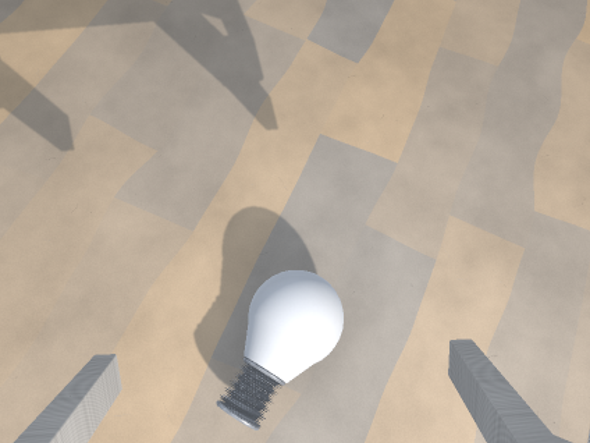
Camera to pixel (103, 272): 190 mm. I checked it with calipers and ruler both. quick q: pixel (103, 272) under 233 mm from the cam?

yes

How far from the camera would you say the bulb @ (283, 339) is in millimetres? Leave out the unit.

152

